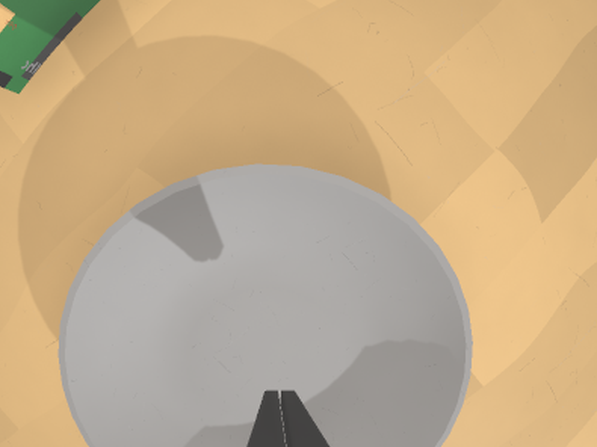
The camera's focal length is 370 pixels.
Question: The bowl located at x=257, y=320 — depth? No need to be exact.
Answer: 15 centimetres

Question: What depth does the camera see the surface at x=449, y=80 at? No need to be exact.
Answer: 15 centimetres

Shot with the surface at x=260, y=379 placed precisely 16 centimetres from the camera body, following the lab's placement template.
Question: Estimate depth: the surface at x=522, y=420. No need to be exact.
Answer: 18 centimetres

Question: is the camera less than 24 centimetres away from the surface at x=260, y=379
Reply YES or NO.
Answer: YES

